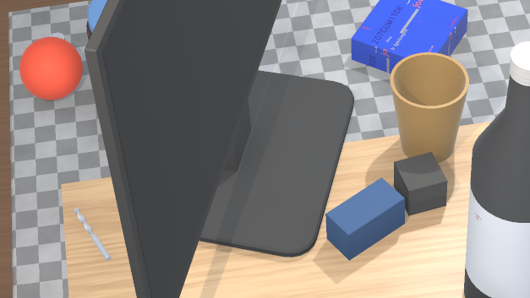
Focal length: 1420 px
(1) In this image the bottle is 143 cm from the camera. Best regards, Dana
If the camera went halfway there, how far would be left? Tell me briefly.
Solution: Going by the figure you gave, it's 71.5 cm.
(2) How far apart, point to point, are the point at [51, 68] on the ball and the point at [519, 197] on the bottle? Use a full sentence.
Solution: The point at [51, 68] on the ball and the point at [519, 197] on the bottle are 67.4 cm apart.
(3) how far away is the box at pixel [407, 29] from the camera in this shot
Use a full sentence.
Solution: Measured from the camera, the box at pixel [407, 29] is 188.6 cm away.
